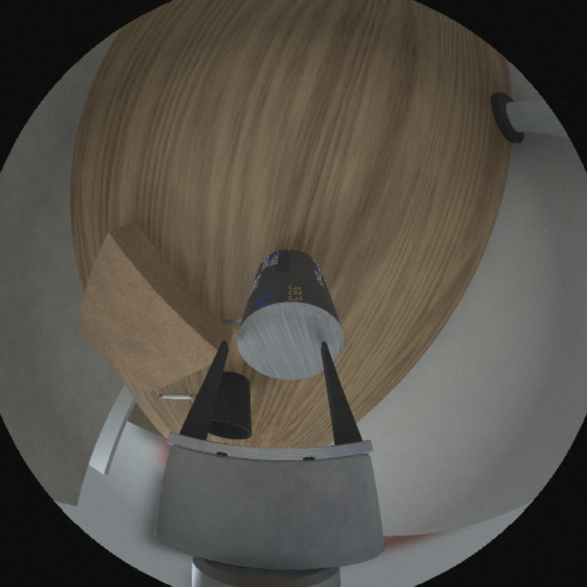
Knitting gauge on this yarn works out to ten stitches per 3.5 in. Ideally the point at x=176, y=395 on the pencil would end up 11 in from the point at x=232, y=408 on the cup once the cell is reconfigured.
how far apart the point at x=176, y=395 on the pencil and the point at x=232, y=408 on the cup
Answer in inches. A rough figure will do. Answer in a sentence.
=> As the crow flies, the point at x=176, y=395 on the pencil to the point at x=232, y=408 on the cup is 9 in.
